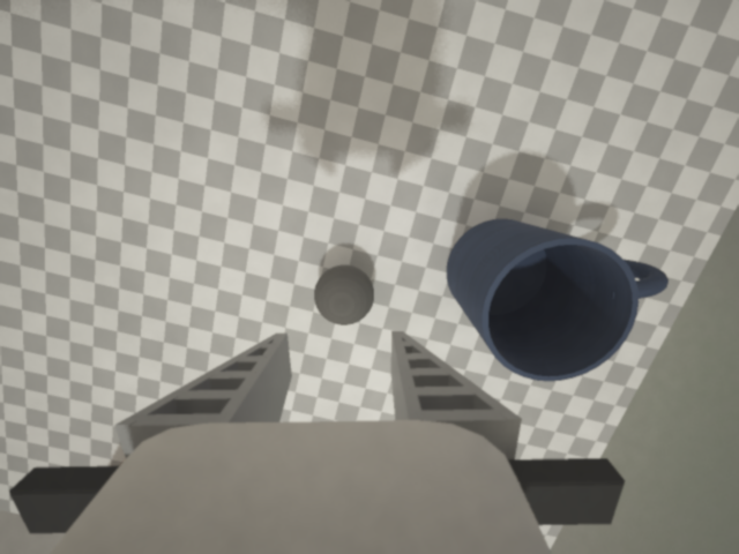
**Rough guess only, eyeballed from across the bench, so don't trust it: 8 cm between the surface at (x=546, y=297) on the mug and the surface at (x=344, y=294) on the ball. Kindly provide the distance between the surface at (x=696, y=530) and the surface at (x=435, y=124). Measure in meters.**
2.326 meters

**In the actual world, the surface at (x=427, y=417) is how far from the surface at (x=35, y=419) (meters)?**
0.398 meters

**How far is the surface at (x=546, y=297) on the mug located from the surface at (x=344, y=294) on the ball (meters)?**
0.145 meters

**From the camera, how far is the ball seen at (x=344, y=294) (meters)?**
0.215 meters

